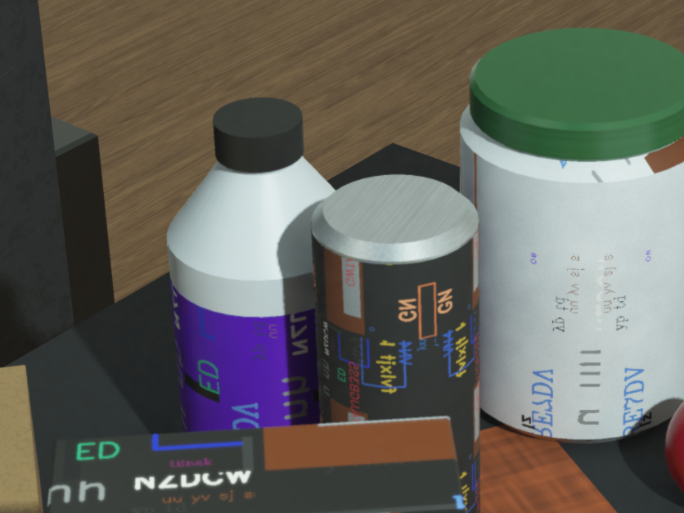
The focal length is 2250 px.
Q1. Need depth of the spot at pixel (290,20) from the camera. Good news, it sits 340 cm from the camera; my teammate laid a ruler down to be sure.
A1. Seen from the camera, the spot at pixel (290,20) lies at a depth of 340 cm.

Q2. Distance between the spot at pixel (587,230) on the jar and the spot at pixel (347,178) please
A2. Going straight from the spot at pixel (587,230) on the jar to the spot at pixel (347,178) covers 25.3 cm.

